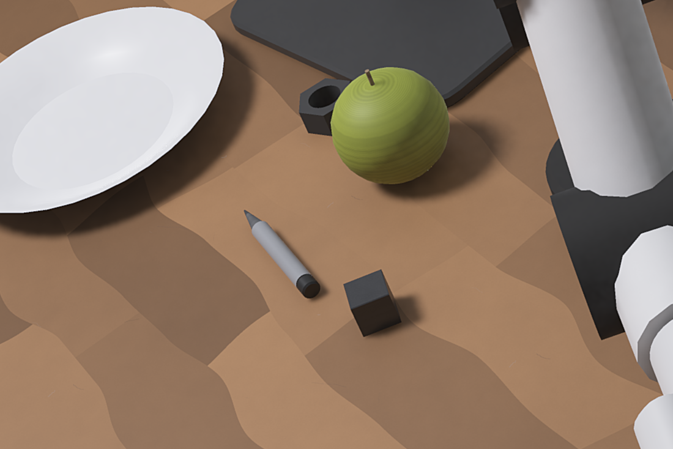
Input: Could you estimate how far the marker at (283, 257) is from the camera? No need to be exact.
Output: ~49 inches
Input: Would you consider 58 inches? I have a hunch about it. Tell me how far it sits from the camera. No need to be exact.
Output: ~49 inches
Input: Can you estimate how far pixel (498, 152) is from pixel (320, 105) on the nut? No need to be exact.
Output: ~5 inches
